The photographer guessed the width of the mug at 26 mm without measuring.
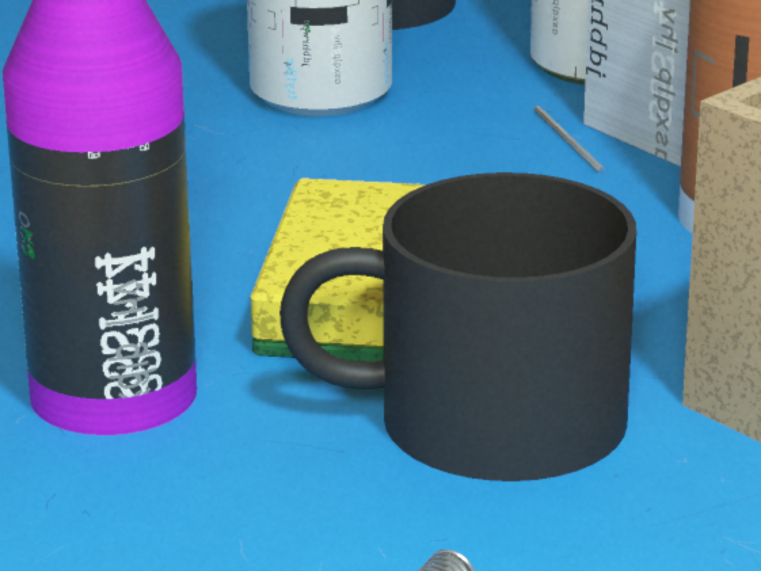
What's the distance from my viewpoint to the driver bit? About 1099 mm.
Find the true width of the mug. About 124 mm.
